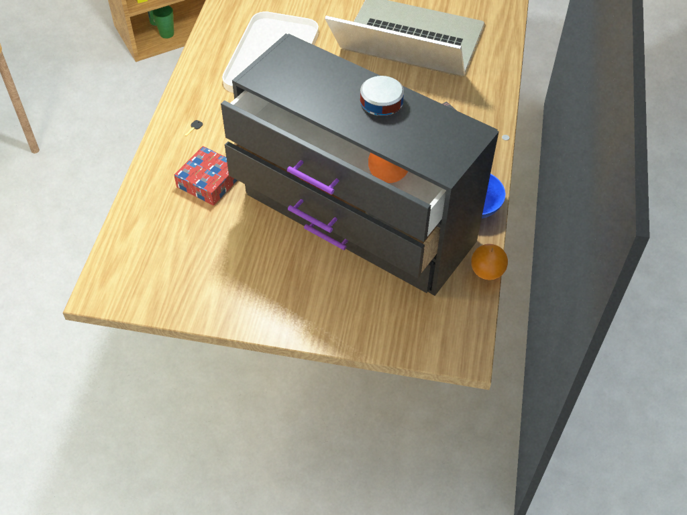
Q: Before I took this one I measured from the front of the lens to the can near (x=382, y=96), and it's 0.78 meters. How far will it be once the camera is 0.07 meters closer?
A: 0.71 meters
